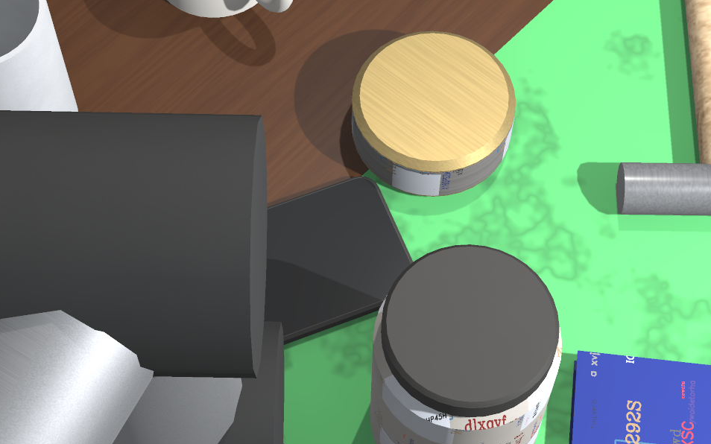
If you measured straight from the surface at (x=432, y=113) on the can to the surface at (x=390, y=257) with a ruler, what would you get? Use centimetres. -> 7.7
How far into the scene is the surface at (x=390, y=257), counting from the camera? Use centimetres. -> 81.6
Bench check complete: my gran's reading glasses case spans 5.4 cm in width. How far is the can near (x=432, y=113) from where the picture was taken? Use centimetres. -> 82.3
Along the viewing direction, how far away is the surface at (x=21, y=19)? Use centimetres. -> 82.3
